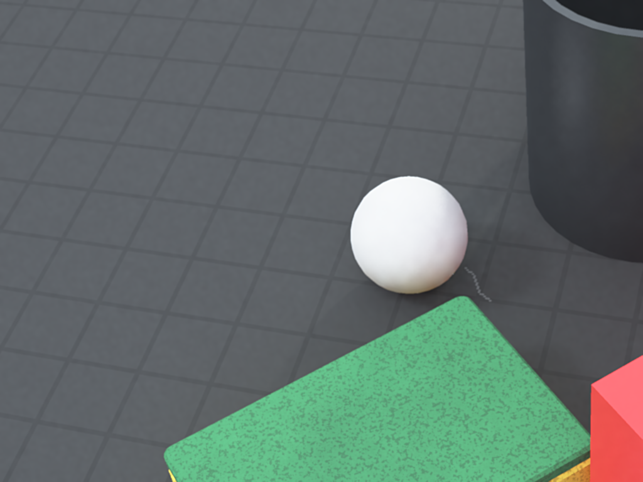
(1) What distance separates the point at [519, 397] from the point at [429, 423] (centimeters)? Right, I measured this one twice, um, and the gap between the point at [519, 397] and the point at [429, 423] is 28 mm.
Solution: 2.8 cm
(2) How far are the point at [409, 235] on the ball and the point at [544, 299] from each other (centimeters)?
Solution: About 5.6 cm
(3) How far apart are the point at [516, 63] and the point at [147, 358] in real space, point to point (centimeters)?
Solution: About 19.7 cm
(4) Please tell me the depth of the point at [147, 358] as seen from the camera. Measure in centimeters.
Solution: About 48.8 cm
